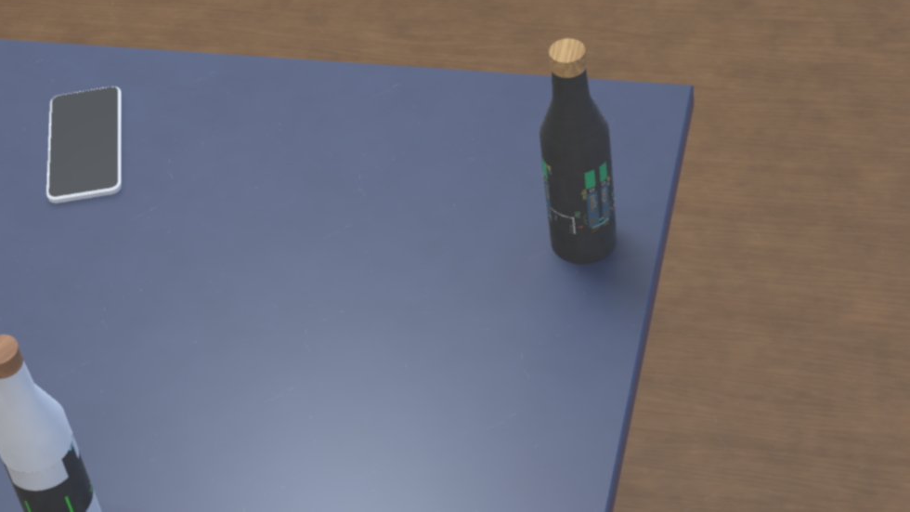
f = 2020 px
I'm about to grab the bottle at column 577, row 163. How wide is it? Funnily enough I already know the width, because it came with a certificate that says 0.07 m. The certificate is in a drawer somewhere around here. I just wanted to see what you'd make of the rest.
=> 0.07 m
